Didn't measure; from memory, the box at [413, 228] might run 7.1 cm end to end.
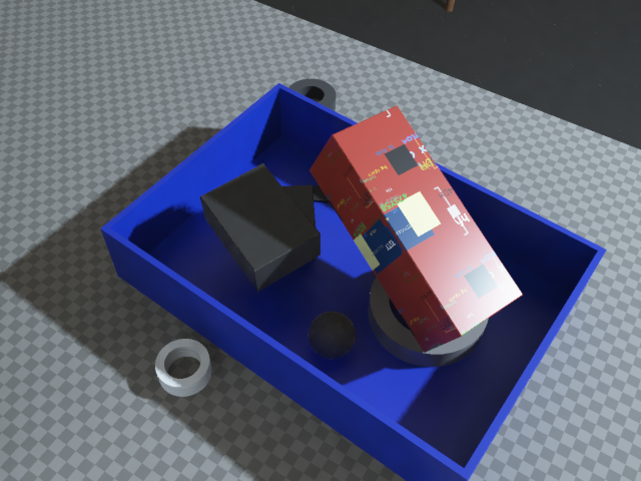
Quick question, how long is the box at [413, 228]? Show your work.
Distance from the camera ≈ 56.0 cm
Edge pixels: (344, 129), (475, 326)
Apparent size = √((475 − 344)² + (326 − 129)²) = 237 px
Focal length ≈ 680 px
Real size = distance from the camera × apparent size ÷ focal length = 56.0 × 237 ÷ 680 = 19.5 cm
